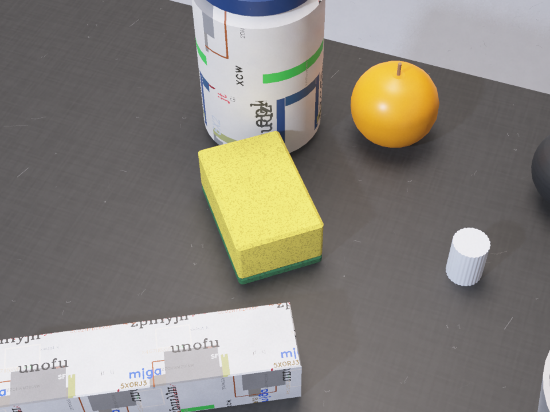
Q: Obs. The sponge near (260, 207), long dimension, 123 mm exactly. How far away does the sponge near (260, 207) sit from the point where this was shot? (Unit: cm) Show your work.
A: True size = 12.3 cm (from the question)
Edges: (237, 141), (288, 271)
Size in the image = sqrt((288 - 237)^2 + (271 - 141)^2) = 140 px
Focal length: about 910 px
Distance from the camera = focal length * true size / size in the image = 910 * 12.3 / 140 = 80.0 cm
